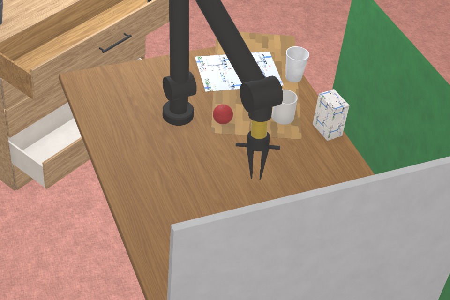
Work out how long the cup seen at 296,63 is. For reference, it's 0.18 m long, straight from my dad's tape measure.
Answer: 0.18 m
